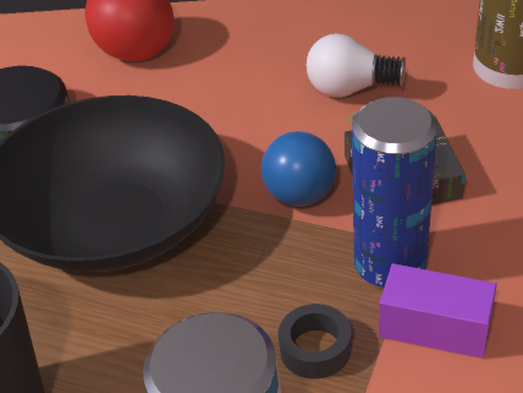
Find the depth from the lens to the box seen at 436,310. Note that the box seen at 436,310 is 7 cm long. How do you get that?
True size ≈ 7.0 cm, as given
Edge pixels: (380, 298), (490, 321)
Apparent size = sqrt((490 - 380)^2 + (321 - 298)^2) = 112 px
Focal length ≈ 880 px
Depth = focal length * true size / apparent size = 880 * 7.0 / 112 = 55.0 cm
